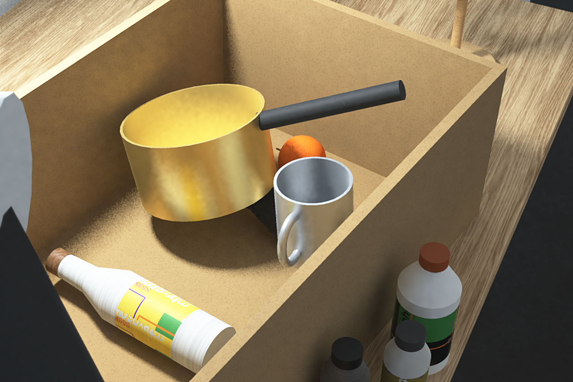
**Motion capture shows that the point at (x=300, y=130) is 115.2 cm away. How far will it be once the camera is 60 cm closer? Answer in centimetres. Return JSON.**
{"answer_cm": 55.2}

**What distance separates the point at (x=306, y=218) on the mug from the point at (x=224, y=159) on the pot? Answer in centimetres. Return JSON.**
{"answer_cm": 10.4}

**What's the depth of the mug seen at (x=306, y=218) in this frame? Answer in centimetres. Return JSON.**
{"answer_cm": 90}

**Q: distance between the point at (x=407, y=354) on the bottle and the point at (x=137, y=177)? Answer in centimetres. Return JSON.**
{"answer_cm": 31.5}

